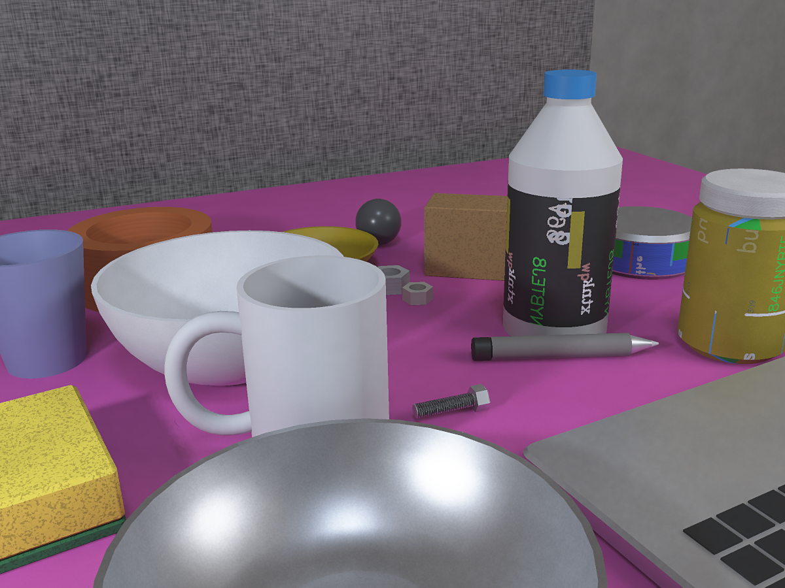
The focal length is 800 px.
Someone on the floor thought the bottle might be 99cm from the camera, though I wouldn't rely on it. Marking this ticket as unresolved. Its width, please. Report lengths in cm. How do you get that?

Depth ≈ 48.7 cm
Edge pixels: (507, 201), (618, 205)
Size in the image = √((618 - 507)² + (205 - 201)²) = 111 px
True size = depth · size in the image / focal length = 48.7 · 111 / 800 = 6.8 cm
